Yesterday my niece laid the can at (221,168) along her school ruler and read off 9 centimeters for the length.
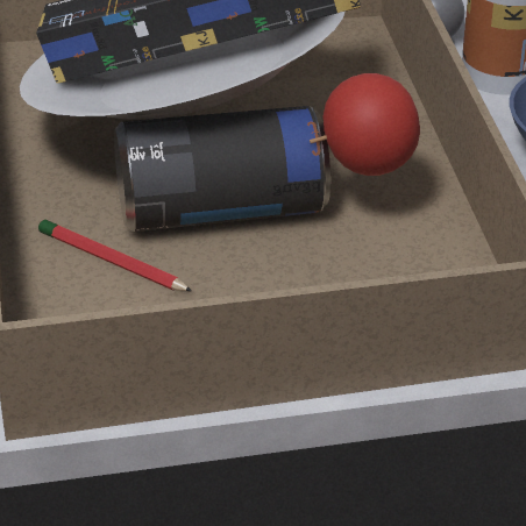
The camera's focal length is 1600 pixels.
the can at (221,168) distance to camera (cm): 68.5
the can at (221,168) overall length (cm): 9
